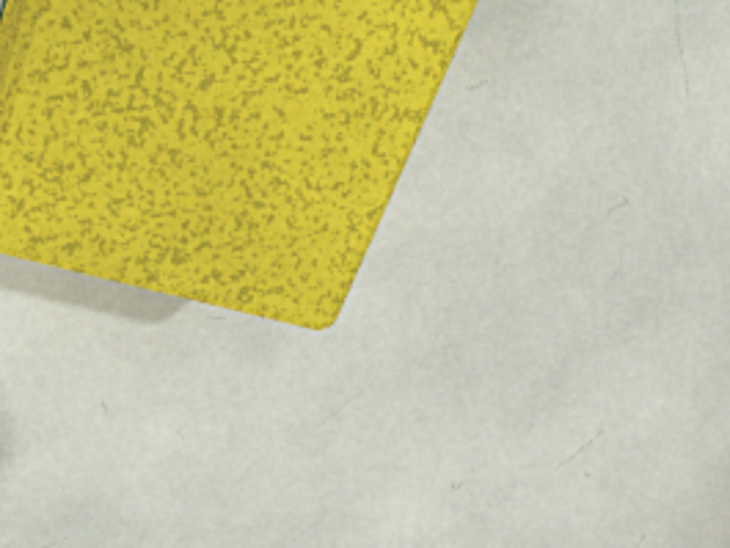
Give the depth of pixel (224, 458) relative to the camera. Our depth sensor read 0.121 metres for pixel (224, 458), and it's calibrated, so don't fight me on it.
0.121 metres
